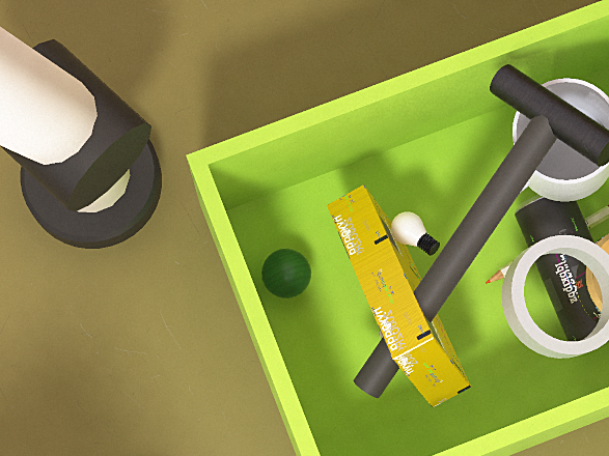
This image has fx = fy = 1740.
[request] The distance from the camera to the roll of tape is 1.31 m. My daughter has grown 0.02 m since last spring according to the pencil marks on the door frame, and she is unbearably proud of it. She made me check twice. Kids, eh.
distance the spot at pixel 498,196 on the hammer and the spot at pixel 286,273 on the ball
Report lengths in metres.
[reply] ~0.2 m
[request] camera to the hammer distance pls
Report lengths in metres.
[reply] ~1.26 m
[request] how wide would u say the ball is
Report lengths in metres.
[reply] ~0.04 m
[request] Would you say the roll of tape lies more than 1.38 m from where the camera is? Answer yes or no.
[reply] no
